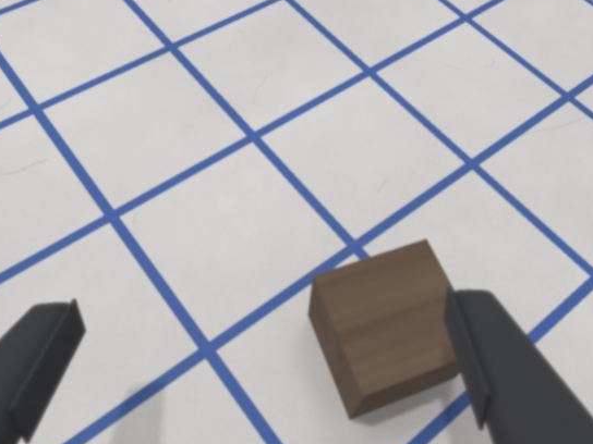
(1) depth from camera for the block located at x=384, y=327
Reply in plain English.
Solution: The depth is 0.118 m.
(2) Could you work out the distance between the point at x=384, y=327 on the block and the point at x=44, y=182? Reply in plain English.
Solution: 0.109 m
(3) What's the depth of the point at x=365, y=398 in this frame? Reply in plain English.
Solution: I'd say 0.113 m.
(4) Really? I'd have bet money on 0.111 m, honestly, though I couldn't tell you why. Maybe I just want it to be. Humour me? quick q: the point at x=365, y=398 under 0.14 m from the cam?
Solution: Yes
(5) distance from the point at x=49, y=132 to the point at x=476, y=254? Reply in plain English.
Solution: Roughly 0.135 m in a straight line.
